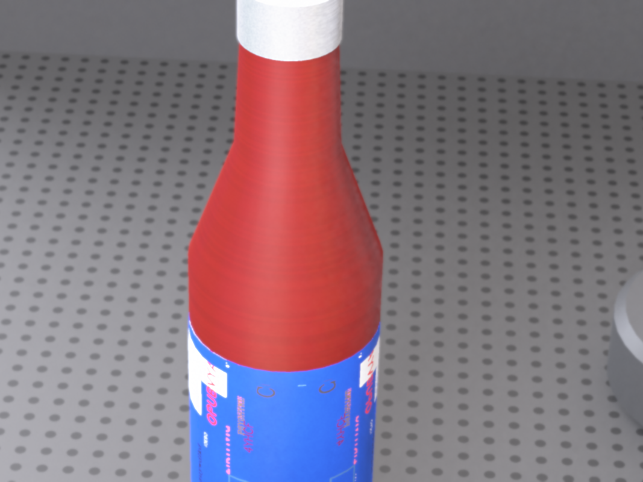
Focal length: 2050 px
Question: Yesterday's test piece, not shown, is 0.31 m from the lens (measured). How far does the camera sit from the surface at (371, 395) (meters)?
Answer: ~0.646 m.

